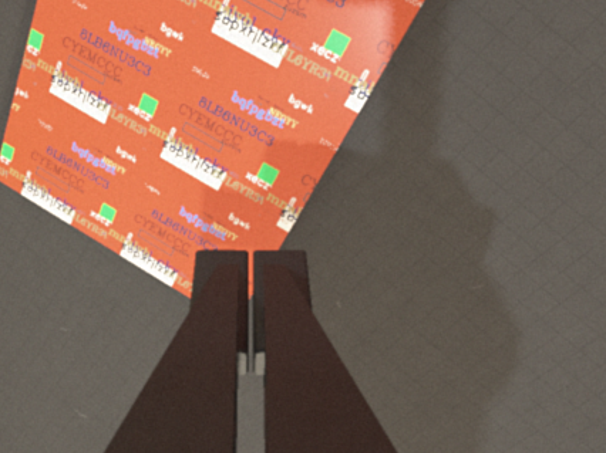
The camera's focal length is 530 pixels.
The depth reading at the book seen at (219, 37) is 0.172m.
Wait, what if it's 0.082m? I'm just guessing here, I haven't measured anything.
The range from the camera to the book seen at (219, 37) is 0.172m.
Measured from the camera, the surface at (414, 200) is 0.19m away.
